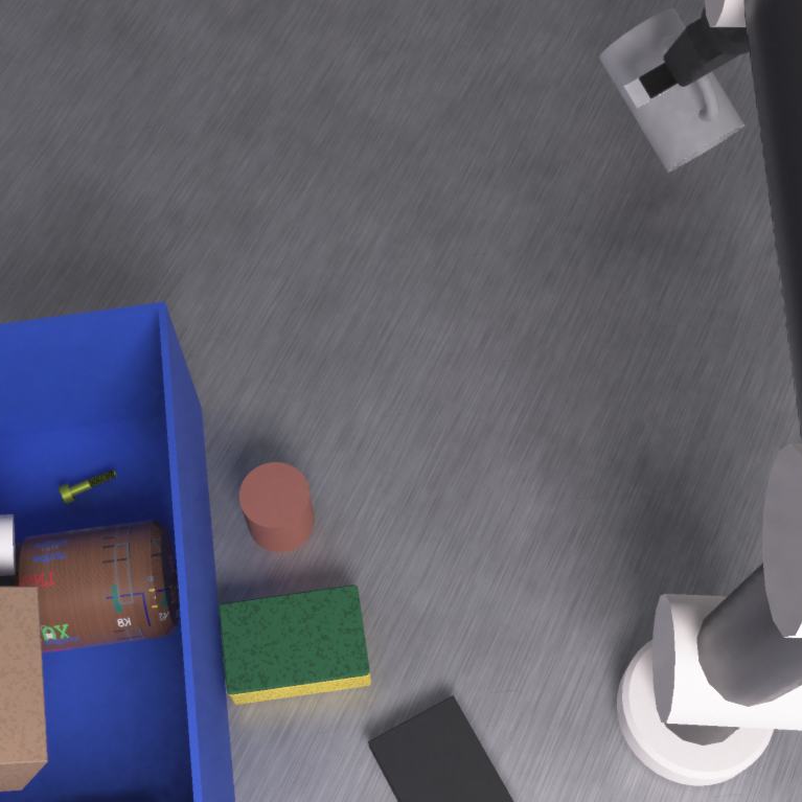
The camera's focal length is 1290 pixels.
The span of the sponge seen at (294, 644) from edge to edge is 7.2 centimeters.
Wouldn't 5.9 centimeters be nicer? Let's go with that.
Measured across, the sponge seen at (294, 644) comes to 7.2 centimeters.
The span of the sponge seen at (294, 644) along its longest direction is 10.1 centimeters.
